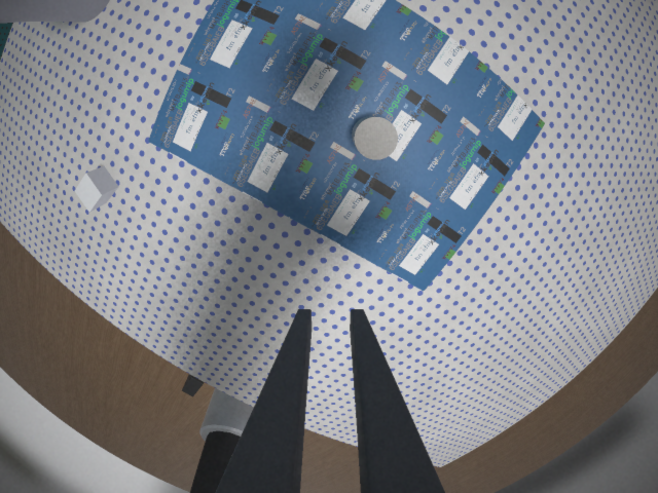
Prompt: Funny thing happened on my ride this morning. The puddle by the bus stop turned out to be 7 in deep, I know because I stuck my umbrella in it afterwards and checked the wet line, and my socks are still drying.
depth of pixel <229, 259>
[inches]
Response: 9.4

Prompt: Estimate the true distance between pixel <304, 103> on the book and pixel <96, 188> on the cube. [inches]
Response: 6.9

